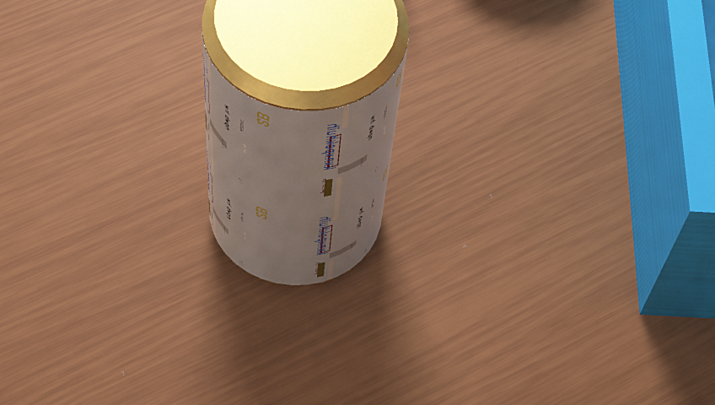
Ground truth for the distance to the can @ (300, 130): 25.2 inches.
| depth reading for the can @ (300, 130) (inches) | 25.2 |
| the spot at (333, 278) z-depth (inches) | 30.1 |
